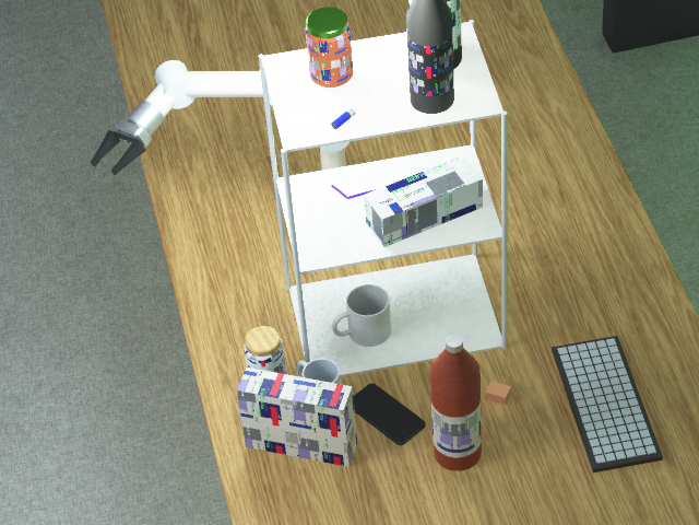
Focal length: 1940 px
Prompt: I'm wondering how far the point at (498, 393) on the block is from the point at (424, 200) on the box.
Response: Approximately 0.41 metres.

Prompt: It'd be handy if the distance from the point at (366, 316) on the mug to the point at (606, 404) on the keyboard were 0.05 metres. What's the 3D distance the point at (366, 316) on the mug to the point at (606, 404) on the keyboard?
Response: Approximately 0.48 metres.

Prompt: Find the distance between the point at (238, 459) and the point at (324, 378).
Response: Approximately 0.22 metres.

